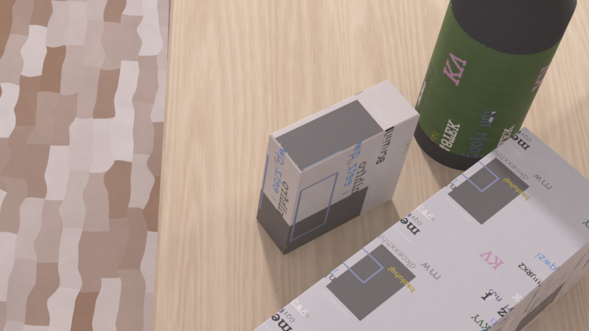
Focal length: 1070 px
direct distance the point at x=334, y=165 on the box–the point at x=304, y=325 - 0.1 meters
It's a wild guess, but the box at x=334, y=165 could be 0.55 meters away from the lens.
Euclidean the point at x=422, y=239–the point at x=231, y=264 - 0.12 meters
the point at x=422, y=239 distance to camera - 0.56 meters
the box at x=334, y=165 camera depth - 0.58 meters
